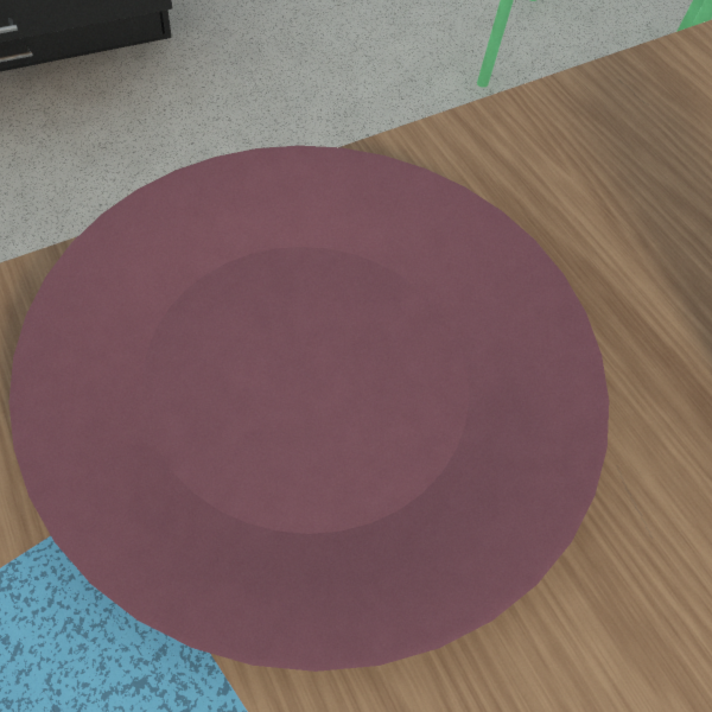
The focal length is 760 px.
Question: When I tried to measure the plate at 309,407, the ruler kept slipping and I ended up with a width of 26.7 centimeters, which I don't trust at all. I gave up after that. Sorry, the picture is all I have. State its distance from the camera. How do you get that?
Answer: Real span ≈ 25.3 cm
Edges: (10, 391), (608, 425)
Span in the image = √((608 − 10)² + (425 − 391)²) = 599 px
Depth = focal length × real span ÷ span in the image = 760 × 25.3 ÷ 599 = 32.1 cm
